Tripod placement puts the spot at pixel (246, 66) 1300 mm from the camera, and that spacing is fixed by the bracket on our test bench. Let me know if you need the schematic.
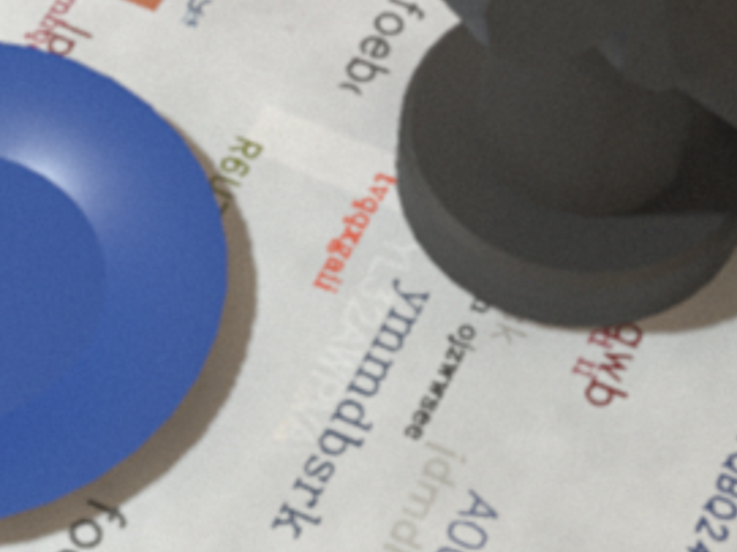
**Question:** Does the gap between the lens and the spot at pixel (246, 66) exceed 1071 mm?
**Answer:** yes

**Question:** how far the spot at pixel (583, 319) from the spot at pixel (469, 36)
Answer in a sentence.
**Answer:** Measured point to point, the spot at pixel (583, 319) and the spot at pixel (469, 36) are 161 mm apart.

